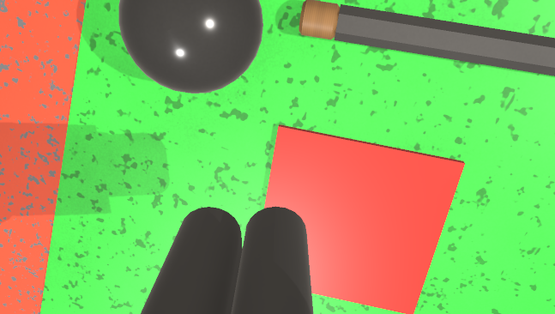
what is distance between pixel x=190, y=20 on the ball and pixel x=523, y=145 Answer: About 11.3 centimeters
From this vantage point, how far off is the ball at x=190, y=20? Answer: About 10.3 centimeters
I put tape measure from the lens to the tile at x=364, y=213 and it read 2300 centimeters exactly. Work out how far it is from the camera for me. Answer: Roughly 15.4 centimeters. The 2300 centimeters figure must have the wrong number or unit.
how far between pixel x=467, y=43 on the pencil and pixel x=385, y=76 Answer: About 2.7 centimeters
